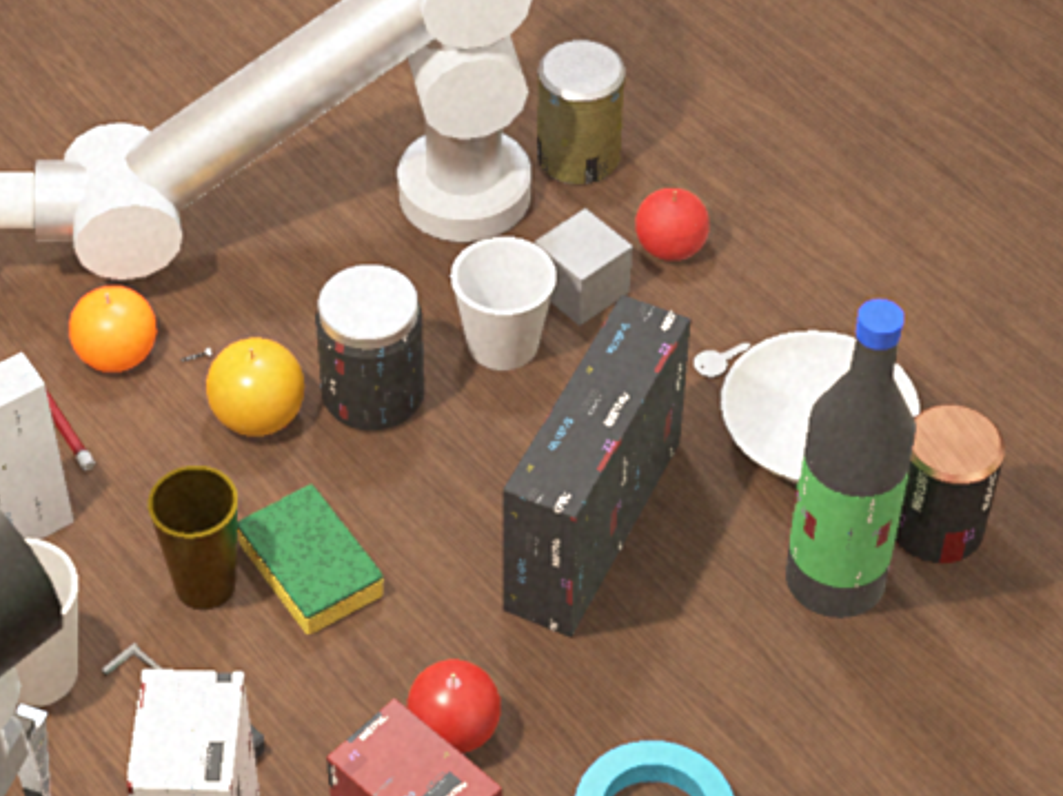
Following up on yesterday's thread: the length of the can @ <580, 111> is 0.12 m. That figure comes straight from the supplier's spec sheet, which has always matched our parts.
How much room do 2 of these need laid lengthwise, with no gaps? 0.24 m
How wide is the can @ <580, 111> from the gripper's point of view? around 0.07 m
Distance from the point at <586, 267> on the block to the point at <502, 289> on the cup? around 0.07 m
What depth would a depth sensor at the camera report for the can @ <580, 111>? around 2.03 m
